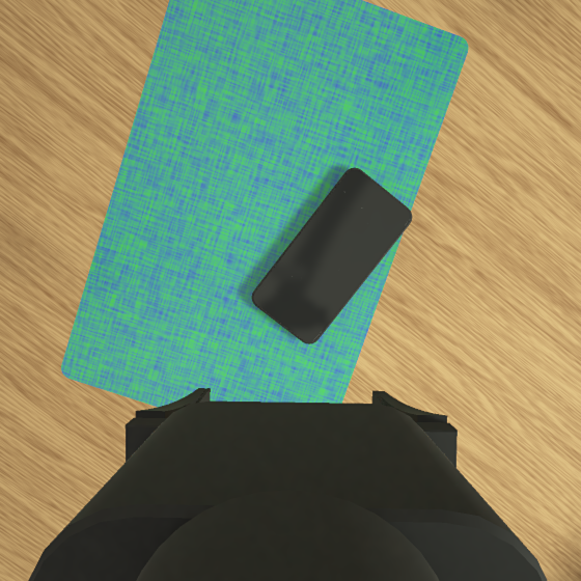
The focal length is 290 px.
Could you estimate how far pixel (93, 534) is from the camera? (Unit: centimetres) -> Approx. 4.9cm
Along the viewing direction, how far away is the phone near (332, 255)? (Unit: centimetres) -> Approx. 25.2cm
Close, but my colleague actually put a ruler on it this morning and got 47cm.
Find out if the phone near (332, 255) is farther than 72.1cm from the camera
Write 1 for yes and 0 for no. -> 0
